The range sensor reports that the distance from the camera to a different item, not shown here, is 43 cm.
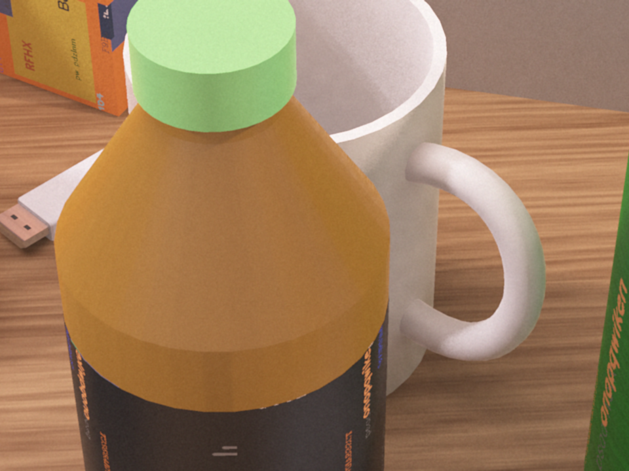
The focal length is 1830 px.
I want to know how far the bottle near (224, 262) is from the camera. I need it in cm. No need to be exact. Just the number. 33
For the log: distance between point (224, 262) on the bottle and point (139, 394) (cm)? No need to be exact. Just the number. 3
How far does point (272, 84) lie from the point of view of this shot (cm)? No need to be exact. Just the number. 32
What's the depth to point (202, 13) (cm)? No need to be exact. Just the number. 33
